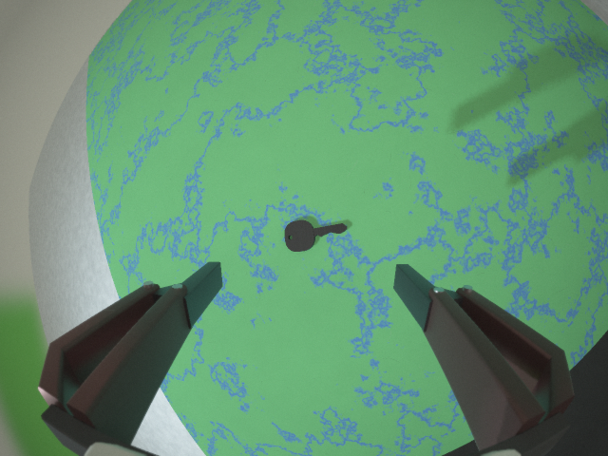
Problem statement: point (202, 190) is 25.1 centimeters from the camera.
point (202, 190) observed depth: 25.1 centimeters
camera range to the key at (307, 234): 20.3 centimeters
